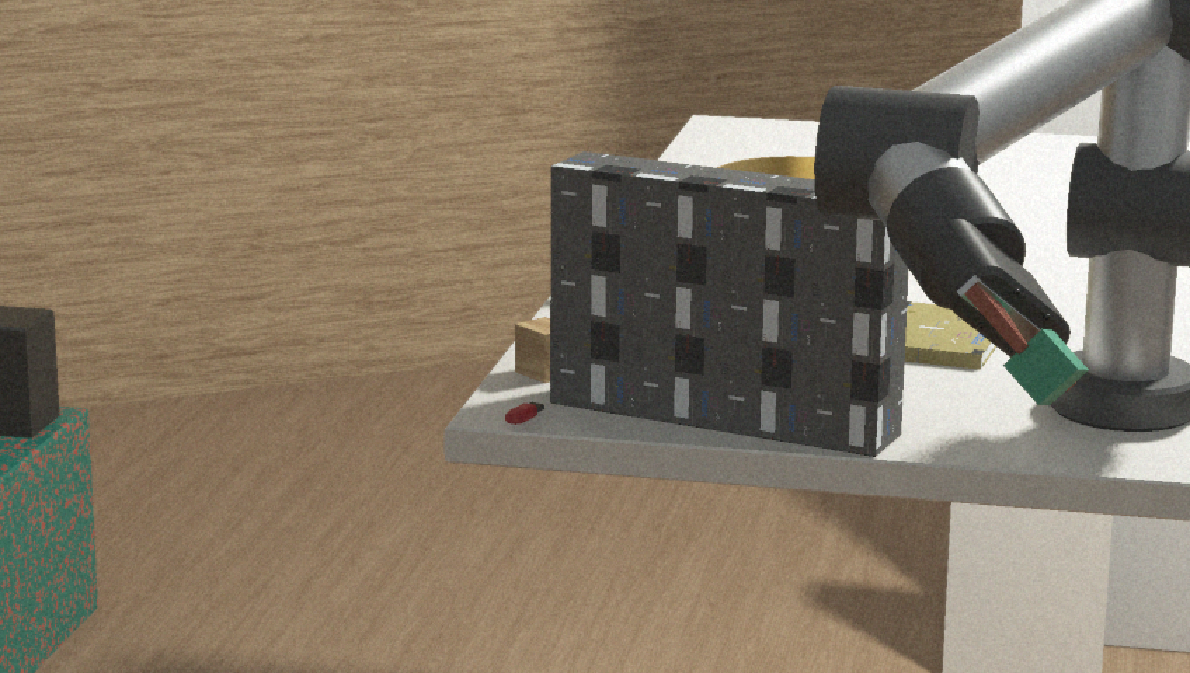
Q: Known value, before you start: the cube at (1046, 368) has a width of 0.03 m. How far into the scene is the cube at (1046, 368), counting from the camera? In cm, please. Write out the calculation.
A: Physical size = 3.0 cm (from the question)
Edge pixels: (1023, 387), (1067, 347)
Apparent size = √((1067 - 1023)² + (387 - 347)²) = 59 px
Focal length ≈ 2710 px
Distance from the camera = focal length × physical size / apparent size = 2710 × 3.0 / 59 = 137.8 cm
